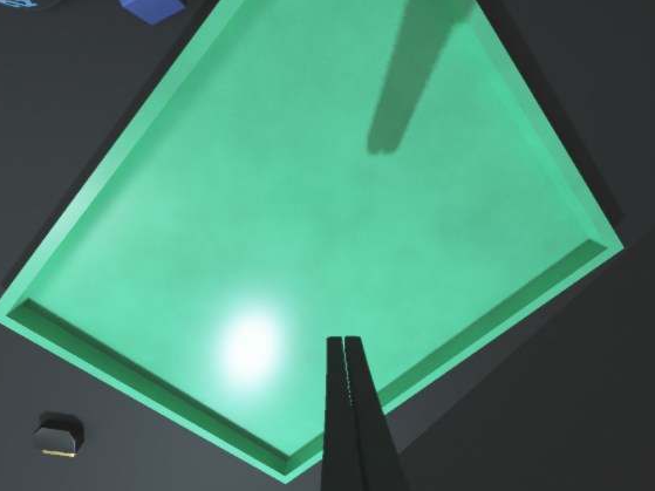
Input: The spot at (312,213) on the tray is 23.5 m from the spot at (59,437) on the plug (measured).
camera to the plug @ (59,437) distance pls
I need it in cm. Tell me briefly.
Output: Approximately 20.6 centimetres.
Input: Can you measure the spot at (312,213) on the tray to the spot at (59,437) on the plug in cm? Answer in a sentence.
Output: That 23.5 m doesn't fit this picture. I'd estimate 23.5 centimetres.
